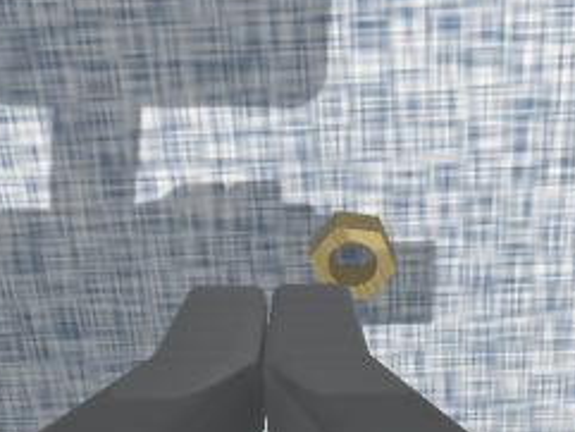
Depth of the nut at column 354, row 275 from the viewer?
I'd say 206 millimetres.

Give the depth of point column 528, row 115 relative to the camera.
Its depth is about 193 millimetres.

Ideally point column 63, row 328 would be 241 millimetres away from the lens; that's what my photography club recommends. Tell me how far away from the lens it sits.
Estimated at 220 millimetres.

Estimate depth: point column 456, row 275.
Approximately 209 millimetres.

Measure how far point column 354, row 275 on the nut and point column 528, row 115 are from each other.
Around 50 millimetres, point to point.

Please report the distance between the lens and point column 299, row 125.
That's 197 millimetres.

